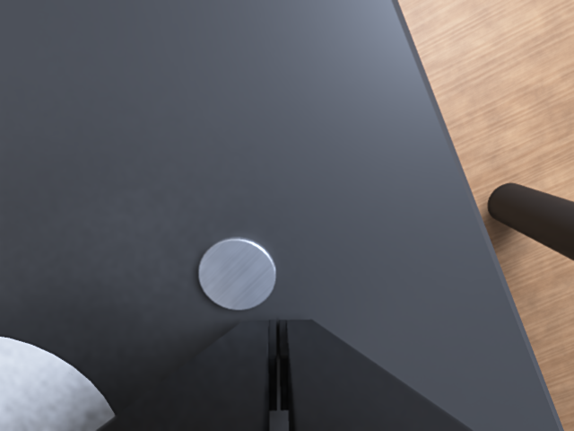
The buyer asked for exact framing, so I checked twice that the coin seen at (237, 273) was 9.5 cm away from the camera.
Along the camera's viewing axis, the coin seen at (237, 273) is 9.5 cm out.
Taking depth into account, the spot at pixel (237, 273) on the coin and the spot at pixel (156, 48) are 5.7 cm apart.
